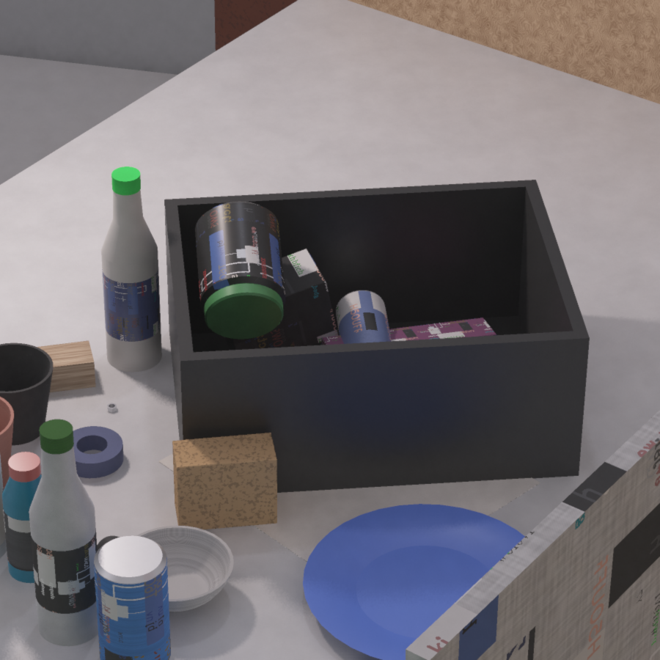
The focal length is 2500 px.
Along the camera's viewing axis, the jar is 2.53 meters out.
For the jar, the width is 0.09 meters.
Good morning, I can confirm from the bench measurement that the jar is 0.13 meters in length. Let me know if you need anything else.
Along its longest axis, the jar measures 0.13 meters.
